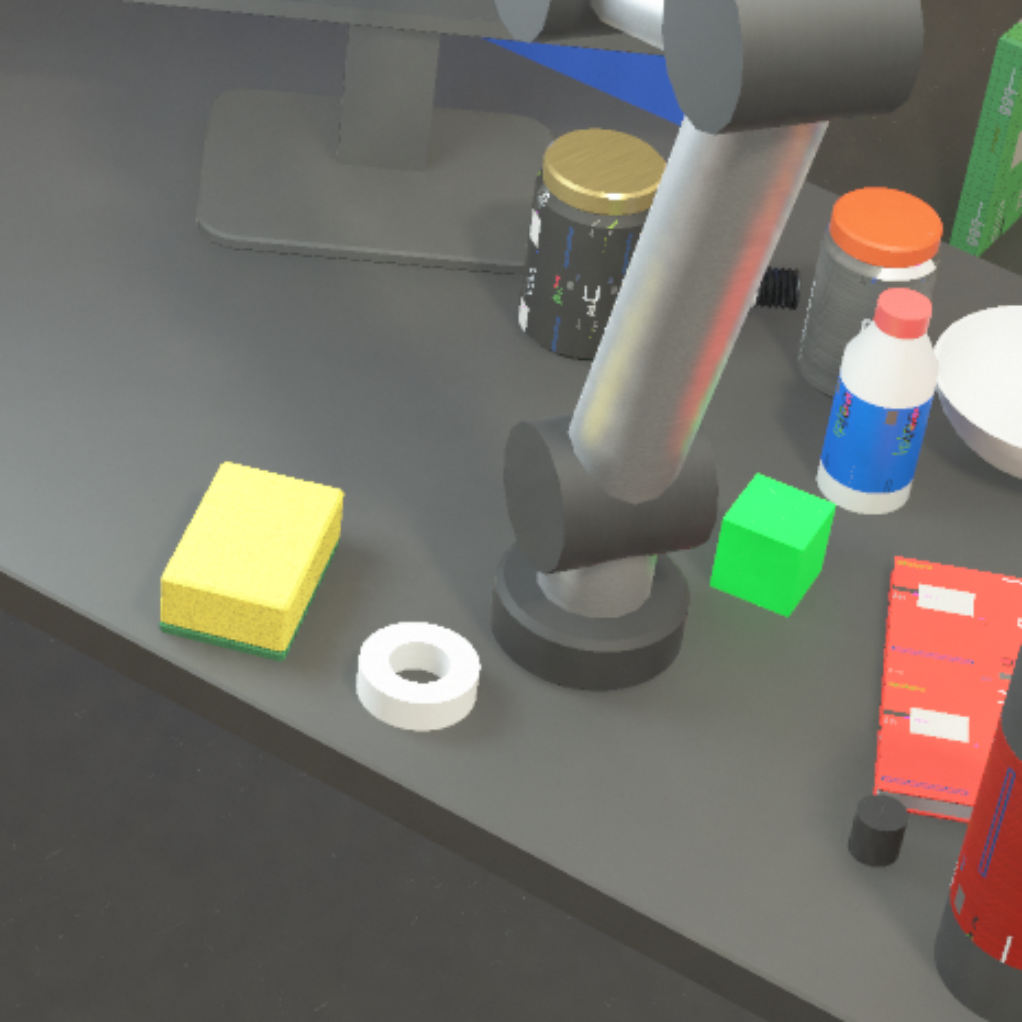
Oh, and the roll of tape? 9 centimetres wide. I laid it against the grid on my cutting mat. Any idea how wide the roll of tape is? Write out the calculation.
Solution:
Actual span = 9.0 cm, as given
There's nothing to calculate: the width is 9.0 cm.
